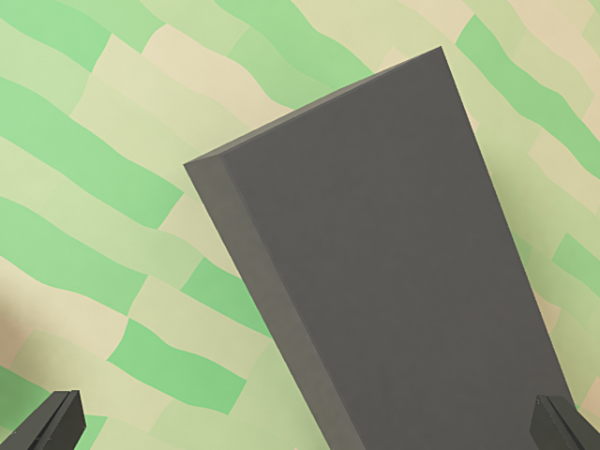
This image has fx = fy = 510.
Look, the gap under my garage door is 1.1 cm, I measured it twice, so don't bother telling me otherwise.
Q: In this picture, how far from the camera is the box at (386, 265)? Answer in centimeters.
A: 15.8 cm
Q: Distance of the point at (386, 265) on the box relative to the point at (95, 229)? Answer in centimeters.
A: 11.8 cm
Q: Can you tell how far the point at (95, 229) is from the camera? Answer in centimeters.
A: 20.3 cm
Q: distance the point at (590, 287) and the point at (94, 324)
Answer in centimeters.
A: 26.8 cm
